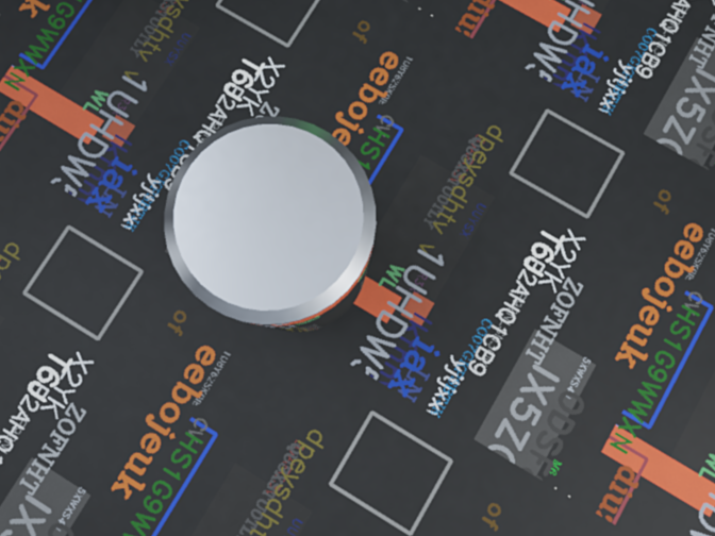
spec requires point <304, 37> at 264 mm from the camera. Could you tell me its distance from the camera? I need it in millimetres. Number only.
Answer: 338
